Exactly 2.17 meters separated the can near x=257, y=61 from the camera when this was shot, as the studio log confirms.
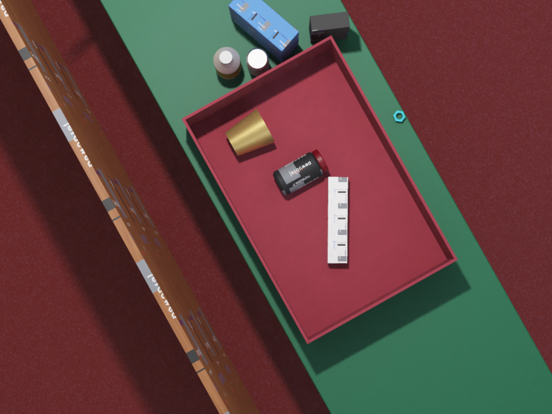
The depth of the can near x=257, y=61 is 2.17 meters.
